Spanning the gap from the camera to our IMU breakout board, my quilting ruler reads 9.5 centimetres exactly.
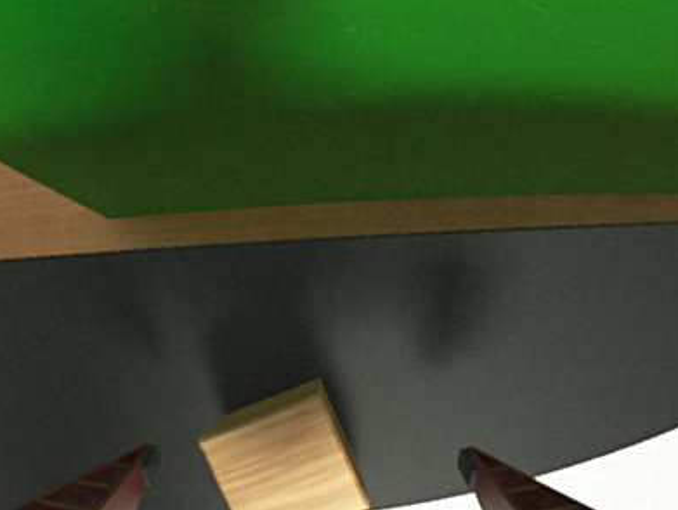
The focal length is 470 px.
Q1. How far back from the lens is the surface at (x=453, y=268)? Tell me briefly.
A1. I'd say 20.2 centimetres.

